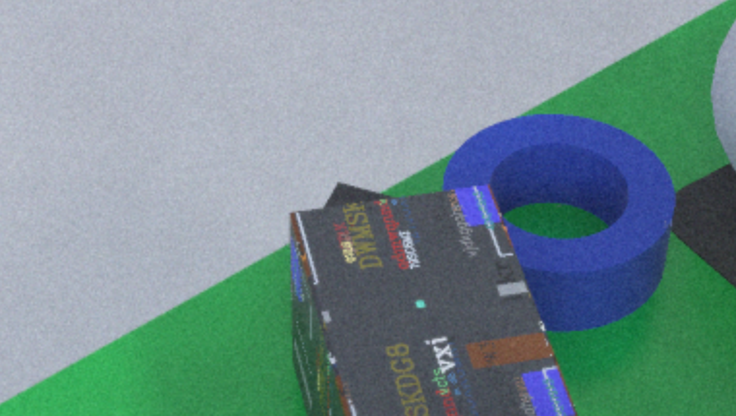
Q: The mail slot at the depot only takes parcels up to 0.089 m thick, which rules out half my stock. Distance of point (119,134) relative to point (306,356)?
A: 1.005 m.
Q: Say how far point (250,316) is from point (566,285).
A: 0.071 m.
